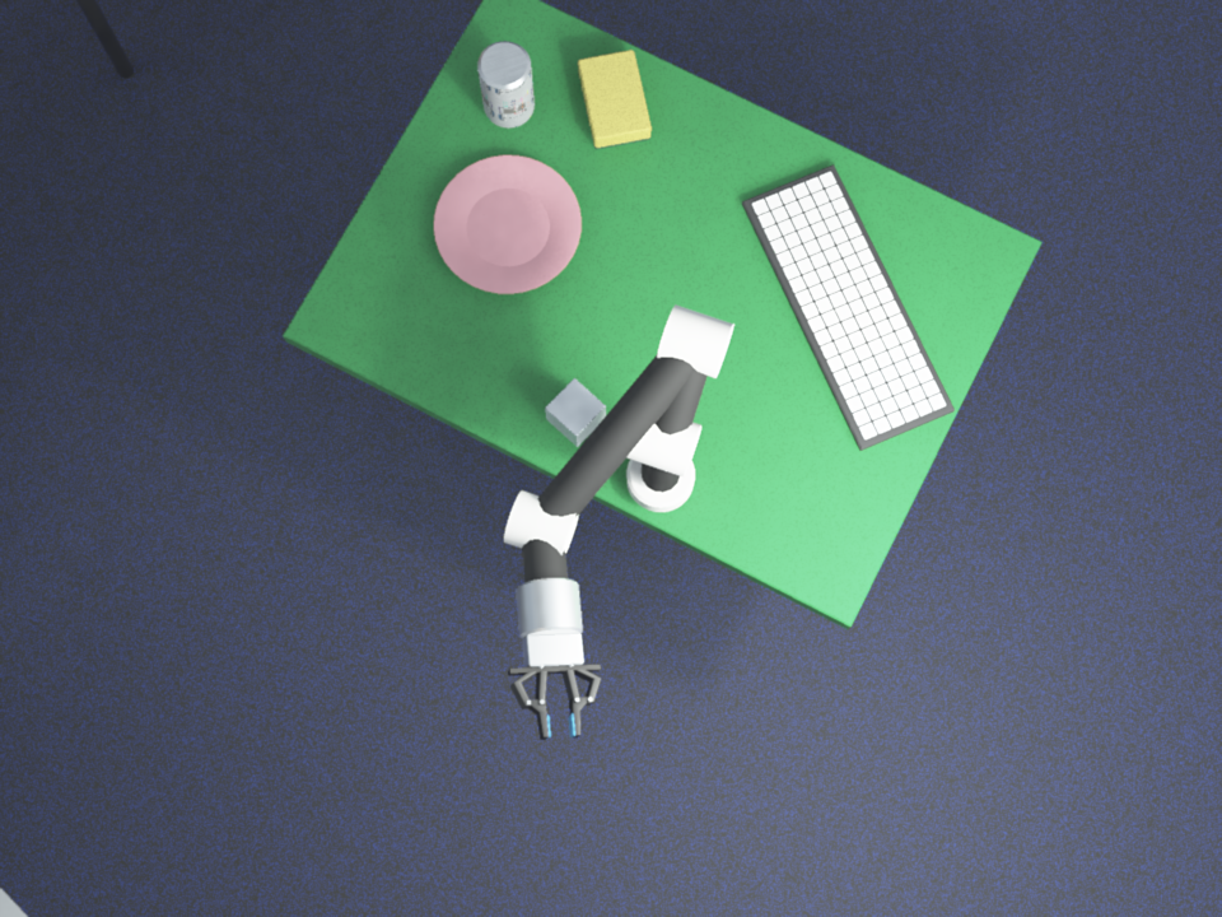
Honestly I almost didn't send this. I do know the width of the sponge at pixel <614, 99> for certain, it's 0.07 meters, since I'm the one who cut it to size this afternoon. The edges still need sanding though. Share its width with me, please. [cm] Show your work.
Actual size = 7.0 cm (given)
There's nothing to calculate: the width is 7.0 cm.
